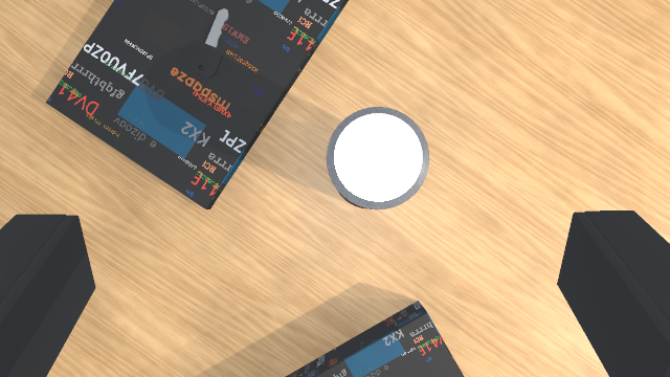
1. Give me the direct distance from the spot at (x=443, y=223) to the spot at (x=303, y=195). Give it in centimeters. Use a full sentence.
The direct distance between the spot at (x=443, y=223) and the spot at (x=303, y=195) works out to 10.5 cm.
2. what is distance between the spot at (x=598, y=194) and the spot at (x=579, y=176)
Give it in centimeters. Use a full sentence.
Between the spot at (x=598, y=194) and the spot at (x=579, y=176), the distance is 1.9 cm.
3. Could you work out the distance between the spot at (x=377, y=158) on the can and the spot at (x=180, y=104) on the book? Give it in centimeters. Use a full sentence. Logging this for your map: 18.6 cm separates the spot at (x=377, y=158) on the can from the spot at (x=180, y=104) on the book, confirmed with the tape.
The distance from the spot at (x=377, y=158) on the can to the spot at (x=180, y=104) on the book is 18.6 cm.
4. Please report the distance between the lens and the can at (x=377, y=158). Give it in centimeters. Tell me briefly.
The can at (x=377, y=158) sits 29.4 cm from the camera.
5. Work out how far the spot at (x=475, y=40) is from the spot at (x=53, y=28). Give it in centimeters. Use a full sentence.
The distance from the spot at (x=475, y=40) to the spot at (x=53, y=28) is 31.5 cm.
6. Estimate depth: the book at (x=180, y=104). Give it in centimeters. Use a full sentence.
In camera coordinates, the book at (x=180, y=104) has a depth of 41.7 cm.
